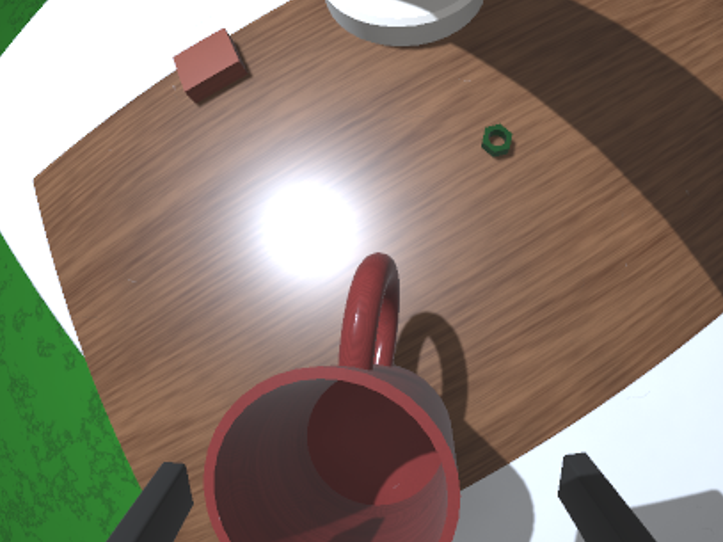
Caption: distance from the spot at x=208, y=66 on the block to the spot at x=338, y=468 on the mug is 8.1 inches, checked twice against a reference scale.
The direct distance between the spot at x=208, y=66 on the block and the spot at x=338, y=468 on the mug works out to 8.1 inches.
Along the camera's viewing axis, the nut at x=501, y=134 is 8.6 inches out.
